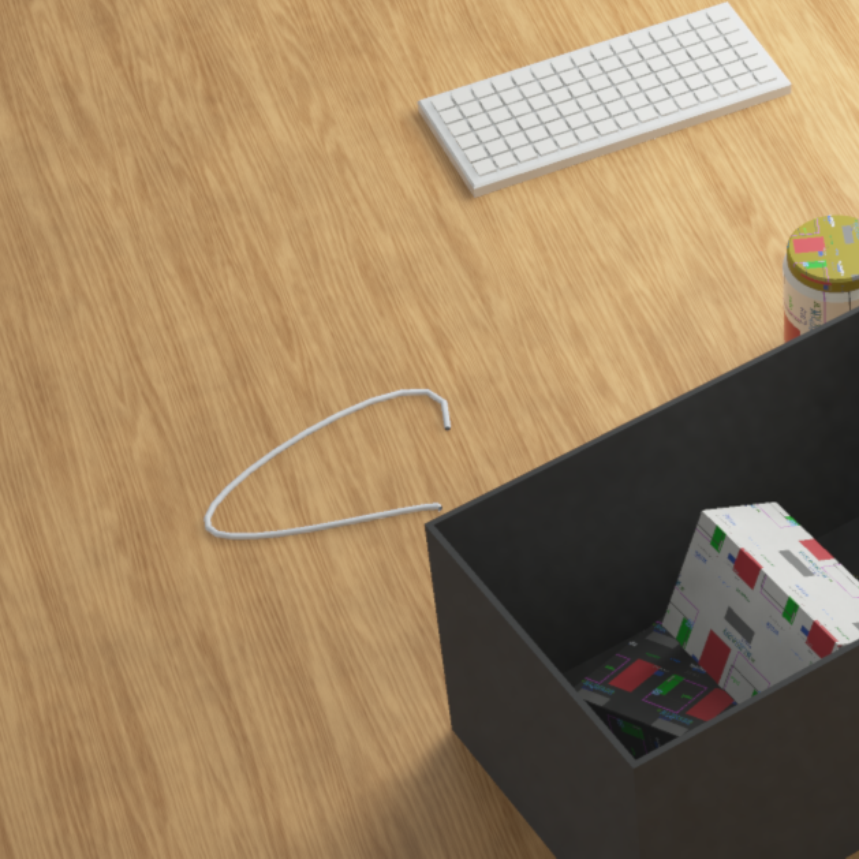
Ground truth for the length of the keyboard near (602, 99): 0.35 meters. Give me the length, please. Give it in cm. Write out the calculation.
Real span = 35.0 cm (your figure)
There's nothing to calculate: the length is 35.0 cm.
